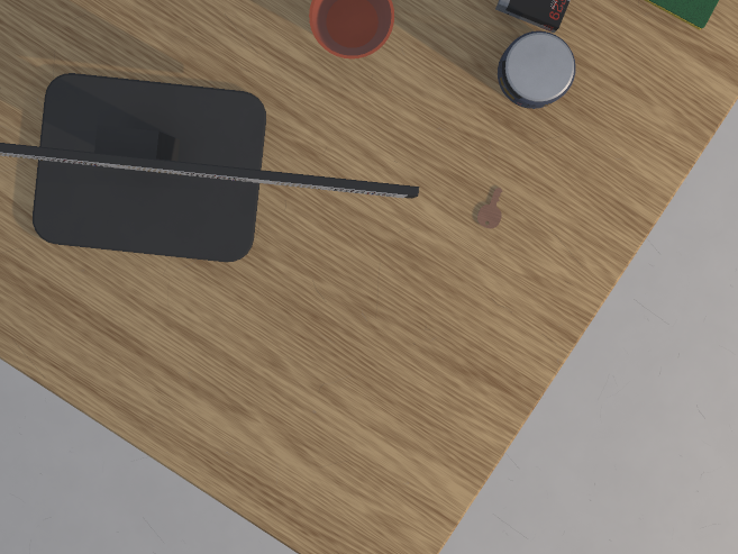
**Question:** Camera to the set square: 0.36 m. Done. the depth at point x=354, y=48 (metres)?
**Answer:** Point x=354, y=48 sits 2.67 m from the camera.

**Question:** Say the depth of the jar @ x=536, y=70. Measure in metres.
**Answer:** The camera depth at the jar @ x=536, y=70 is 2.57 m.

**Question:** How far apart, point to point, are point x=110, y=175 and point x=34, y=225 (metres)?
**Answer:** In the real scene, point x=110, y=175 and point x=34, y=225 are separated by 0.09 m, point to point.

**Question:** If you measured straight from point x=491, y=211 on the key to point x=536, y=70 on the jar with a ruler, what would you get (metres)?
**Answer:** A straight line from point x=491, y=211 on the key to point x=536, y=70 on the jar would be 0.18 m long.

